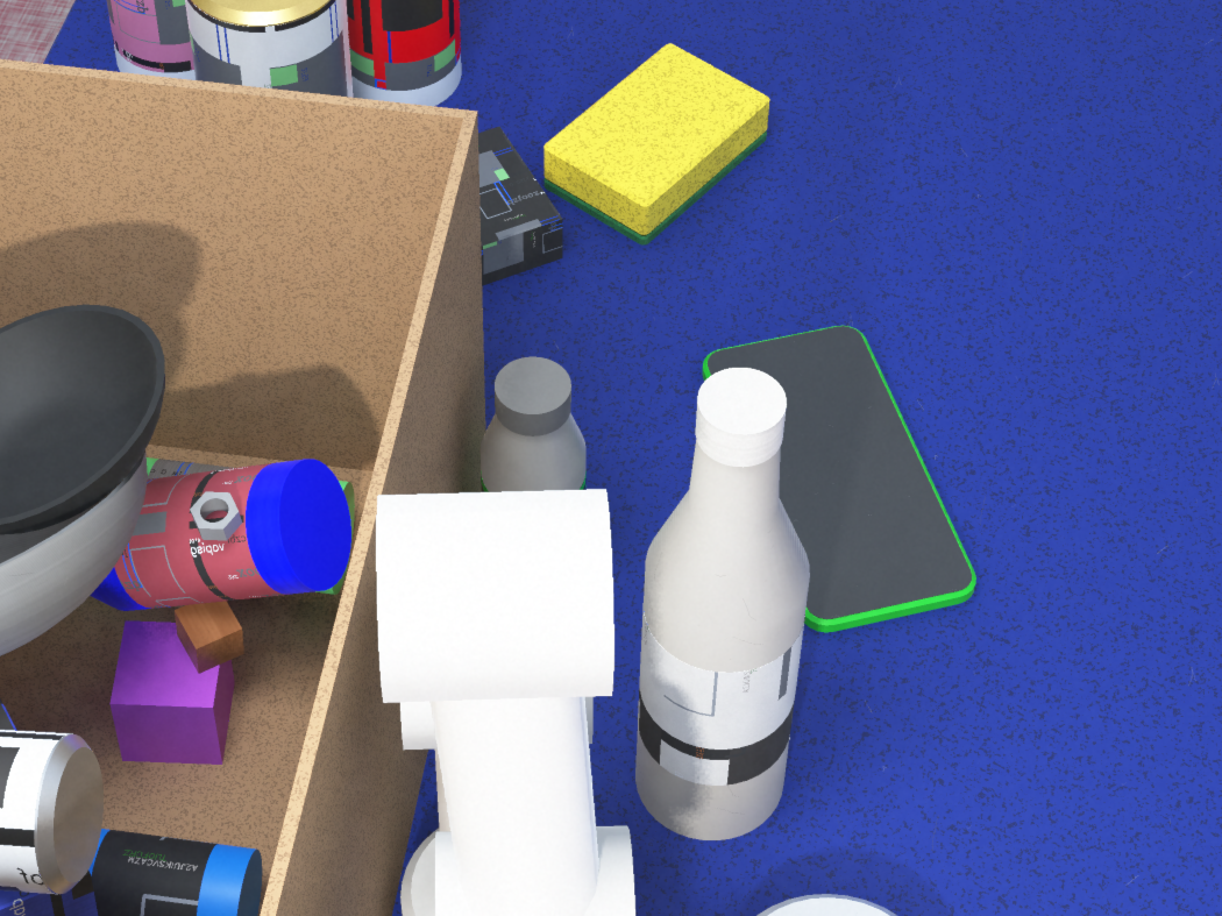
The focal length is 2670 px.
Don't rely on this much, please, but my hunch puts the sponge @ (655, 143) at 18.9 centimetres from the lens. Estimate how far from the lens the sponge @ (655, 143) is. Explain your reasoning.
Actual size: about 6.9 cm
Endpoints: (611, 91), (702, 195)
Size in pixels = sqrt((702 - 611)^2 + (195 - 91)^2) = 138 px
Depth = focal length * actual size / size in pixels = 2670 * 6.9 / 138 = 133.5 cm
